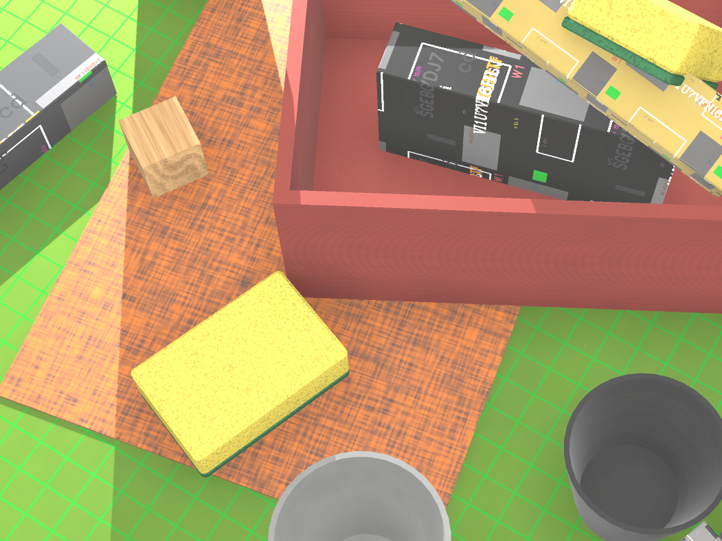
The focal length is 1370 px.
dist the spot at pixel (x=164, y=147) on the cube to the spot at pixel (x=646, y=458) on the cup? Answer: 346 mm
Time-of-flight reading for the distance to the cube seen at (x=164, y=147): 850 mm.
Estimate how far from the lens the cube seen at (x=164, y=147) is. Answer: 850 mm
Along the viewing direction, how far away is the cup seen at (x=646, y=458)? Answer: 790 mm
